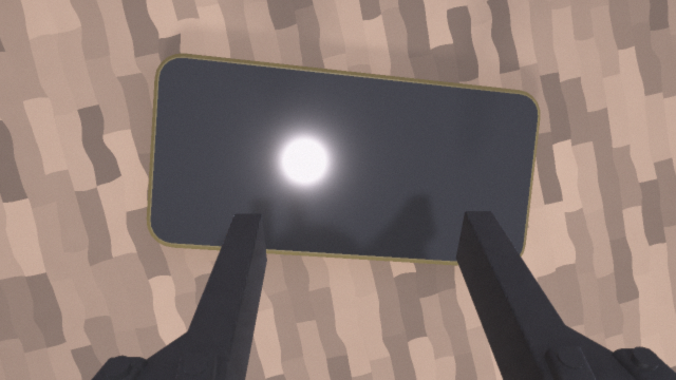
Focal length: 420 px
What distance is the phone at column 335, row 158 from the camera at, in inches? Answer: 6
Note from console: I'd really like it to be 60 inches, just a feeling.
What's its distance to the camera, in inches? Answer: 6
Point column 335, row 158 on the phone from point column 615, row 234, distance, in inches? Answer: 5
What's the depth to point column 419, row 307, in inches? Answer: 7
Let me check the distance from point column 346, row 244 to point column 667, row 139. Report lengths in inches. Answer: 6
